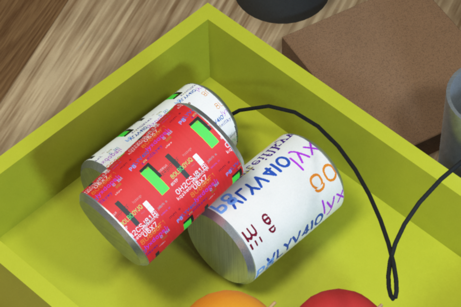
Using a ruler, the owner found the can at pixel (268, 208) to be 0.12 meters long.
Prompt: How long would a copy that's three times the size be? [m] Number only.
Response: 0.36

